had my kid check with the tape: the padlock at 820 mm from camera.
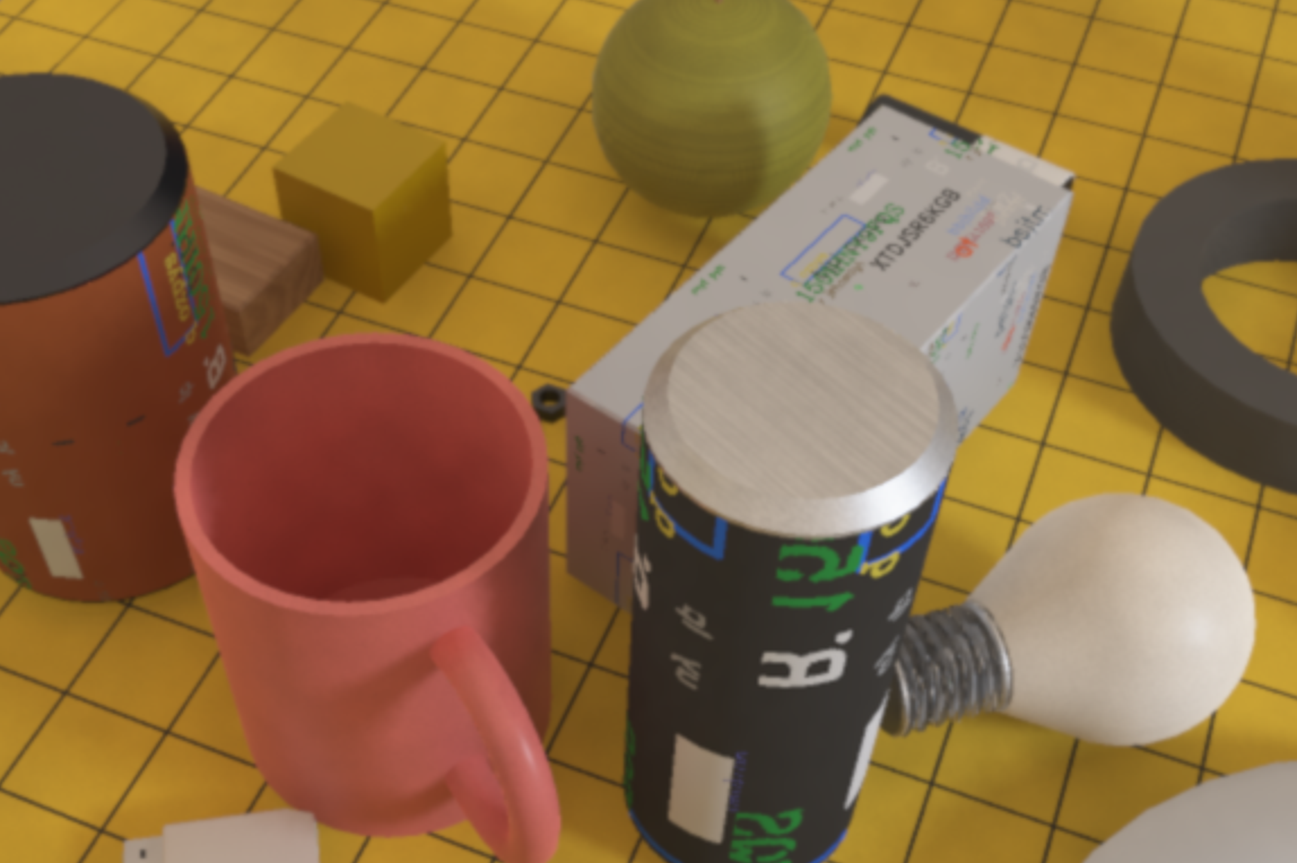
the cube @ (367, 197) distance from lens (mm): 454
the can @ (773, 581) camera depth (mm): 270
